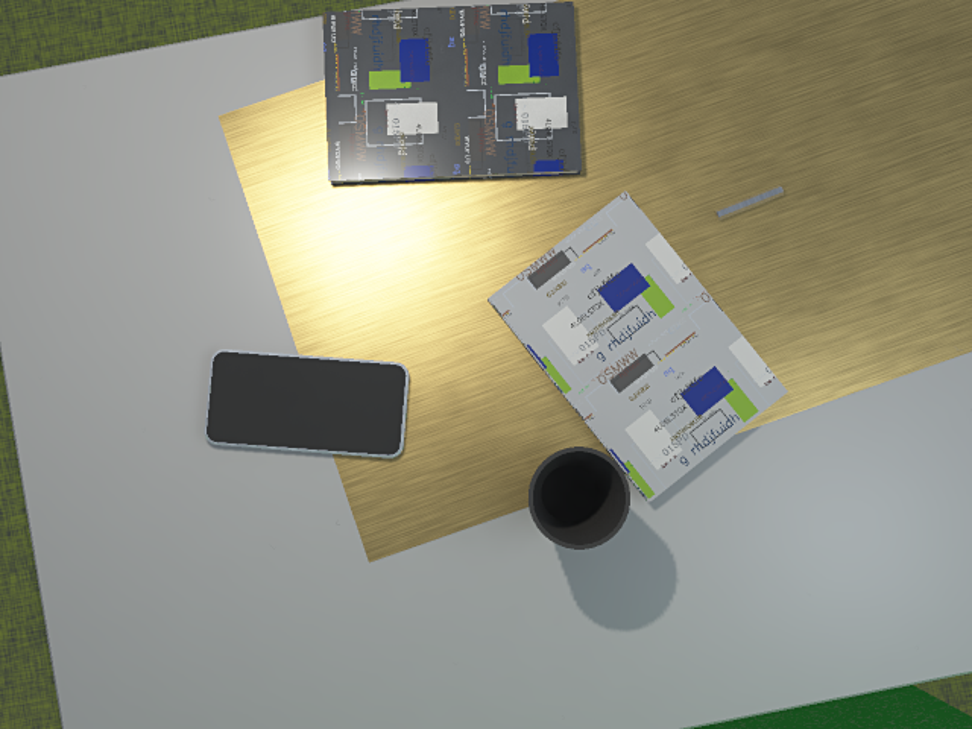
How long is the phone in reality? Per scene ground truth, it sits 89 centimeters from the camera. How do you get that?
Depth = 89.0 cm, as given
Opposite edges: (208, 396), (405, 411)
Span in pixels = sqrt((405 - 208)^2 + (411 - 396)^2) = 198 px
Focal length: about 1220 px
Real span = depth * span in pixels / focal length = 89.0 * 198 / 1220 = 14.4 cm
